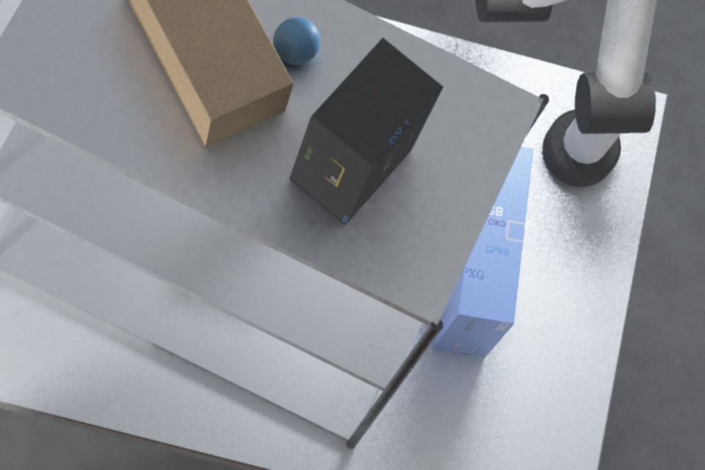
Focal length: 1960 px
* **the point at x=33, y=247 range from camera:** 2.23 m
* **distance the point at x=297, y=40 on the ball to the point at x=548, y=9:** 0.54 m
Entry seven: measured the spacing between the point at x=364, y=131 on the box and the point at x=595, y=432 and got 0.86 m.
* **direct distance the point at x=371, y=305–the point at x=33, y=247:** 0.49 m
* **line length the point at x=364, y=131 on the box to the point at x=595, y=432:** 0.86 m
